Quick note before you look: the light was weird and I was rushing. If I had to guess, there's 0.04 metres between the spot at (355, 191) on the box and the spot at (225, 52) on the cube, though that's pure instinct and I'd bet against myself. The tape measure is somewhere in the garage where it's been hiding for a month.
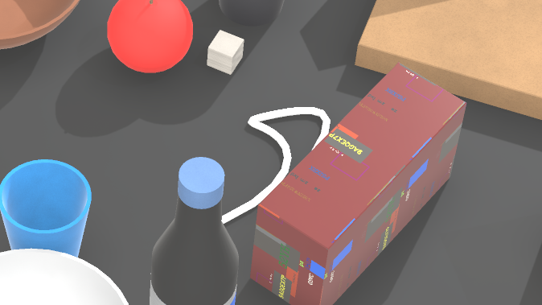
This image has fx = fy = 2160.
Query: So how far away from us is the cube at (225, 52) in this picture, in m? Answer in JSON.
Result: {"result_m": 1.75}
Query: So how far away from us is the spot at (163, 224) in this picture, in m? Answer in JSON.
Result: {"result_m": 1.67}
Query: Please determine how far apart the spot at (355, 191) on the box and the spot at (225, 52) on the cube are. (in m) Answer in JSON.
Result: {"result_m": 0.22}
